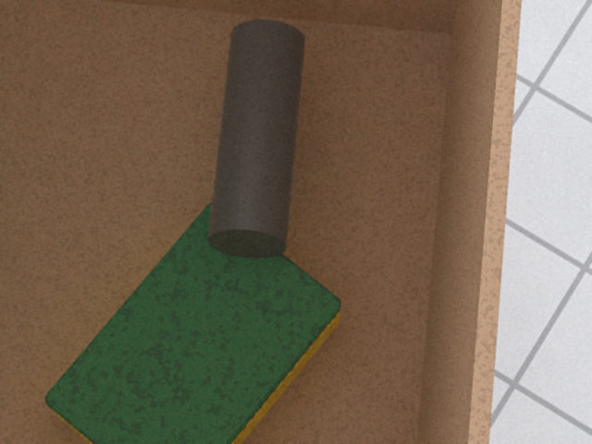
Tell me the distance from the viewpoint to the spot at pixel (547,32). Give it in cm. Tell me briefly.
Close to 64.1 centimeters.
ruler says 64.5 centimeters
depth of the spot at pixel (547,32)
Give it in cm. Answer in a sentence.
It's 64.5 centimeters away.
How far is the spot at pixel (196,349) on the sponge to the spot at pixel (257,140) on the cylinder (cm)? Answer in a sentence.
It comes to 7.7 centimeters.
